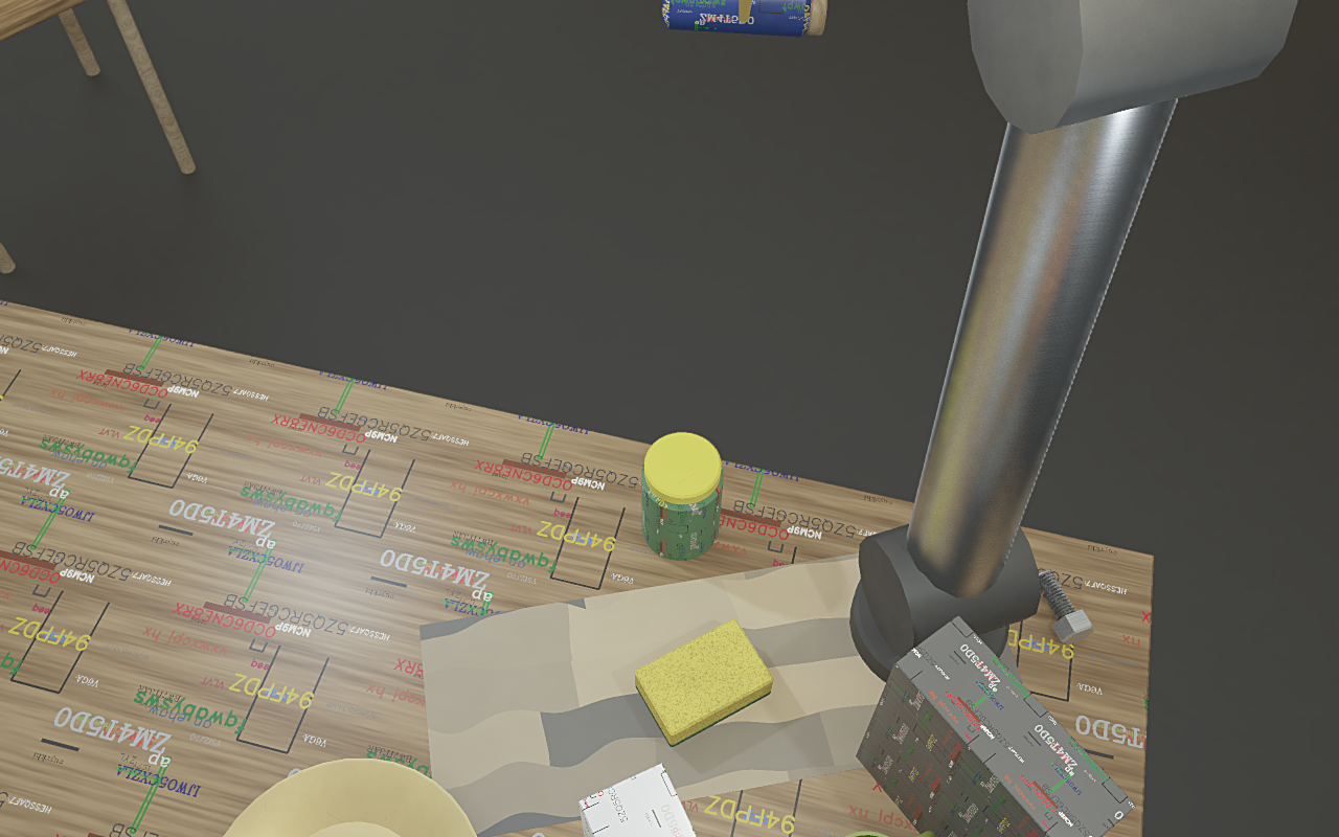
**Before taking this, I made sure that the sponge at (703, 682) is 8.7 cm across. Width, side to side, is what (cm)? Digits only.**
8.7

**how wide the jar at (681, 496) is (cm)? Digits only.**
8.4

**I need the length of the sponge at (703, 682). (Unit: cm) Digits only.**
12.7

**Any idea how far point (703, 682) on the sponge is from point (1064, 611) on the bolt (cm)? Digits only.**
40.3

